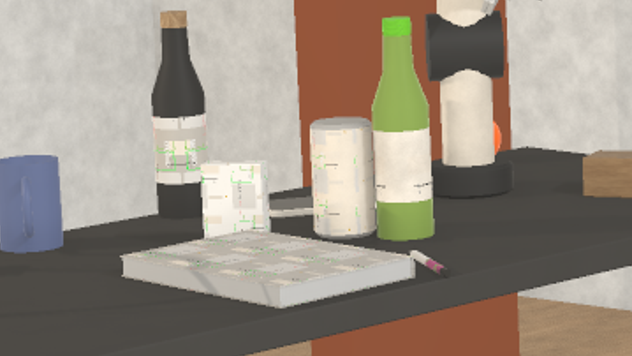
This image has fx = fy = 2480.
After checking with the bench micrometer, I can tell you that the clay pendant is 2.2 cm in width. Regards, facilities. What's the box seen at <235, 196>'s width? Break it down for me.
Distance ≈ 259.6 cm
Opposite edges: (203, 199), (268, 196)
Size in pixels = √((268 − 203)² + (199 − 196)²) = 65 px
Actual size = distance × size in pixels / focal length = 259.6 × 65 / 2480 = 6.8 cm
